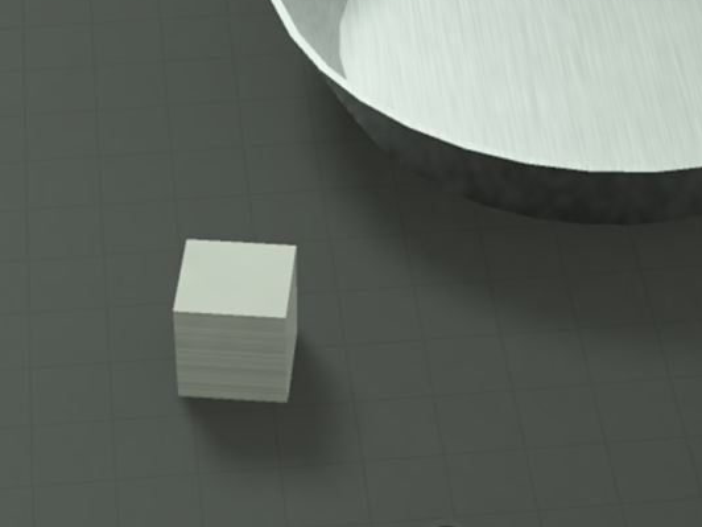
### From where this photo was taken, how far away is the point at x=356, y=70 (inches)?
Roughly 36.4 in

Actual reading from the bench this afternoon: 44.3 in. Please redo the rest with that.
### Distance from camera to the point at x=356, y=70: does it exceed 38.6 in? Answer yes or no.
Yes

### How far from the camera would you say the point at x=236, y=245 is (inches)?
Roughly 38.7 in

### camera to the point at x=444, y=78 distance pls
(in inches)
Roughly 44.1 in

